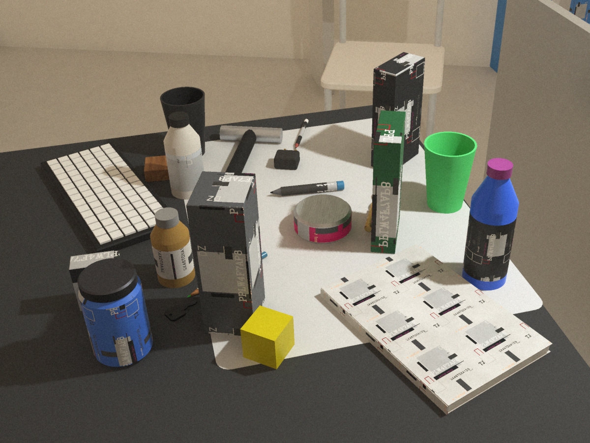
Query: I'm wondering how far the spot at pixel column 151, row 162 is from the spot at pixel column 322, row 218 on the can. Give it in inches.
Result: 14 inches.
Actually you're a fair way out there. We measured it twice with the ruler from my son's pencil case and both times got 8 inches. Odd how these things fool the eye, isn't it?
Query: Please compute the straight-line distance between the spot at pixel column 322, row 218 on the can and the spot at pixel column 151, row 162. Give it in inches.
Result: 8 inches.
